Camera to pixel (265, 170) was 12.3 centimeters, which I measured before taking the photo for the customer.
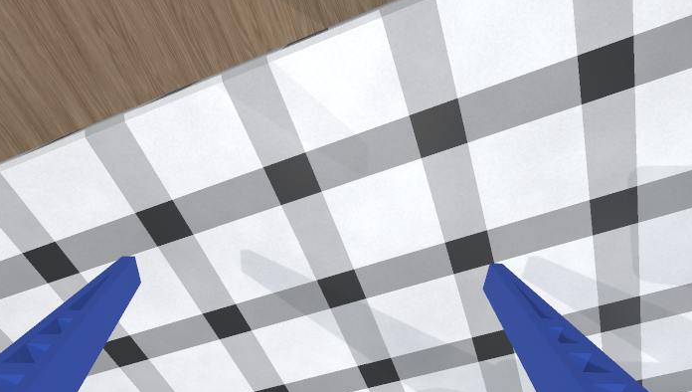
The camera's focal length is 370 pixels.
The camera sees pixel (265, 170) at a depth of 12.3 centimeters.
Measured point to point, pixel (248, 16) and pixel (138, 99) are 32.2 centimeters apart.
